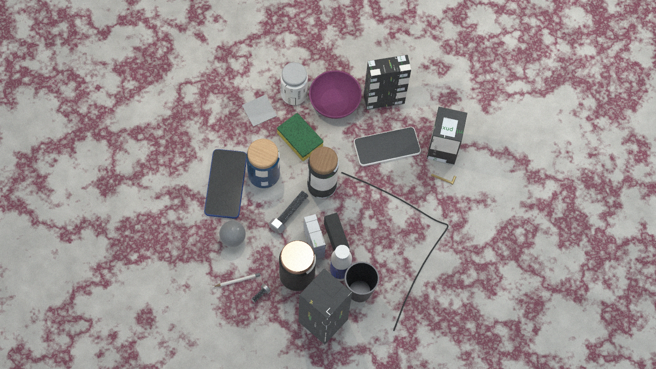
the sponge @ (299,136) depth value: 2.79 m
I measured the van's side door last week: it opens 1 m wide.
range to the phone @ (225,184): 2.77 m
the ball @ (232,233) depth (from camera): 2.67 m
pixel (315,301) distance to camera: 2.48 m
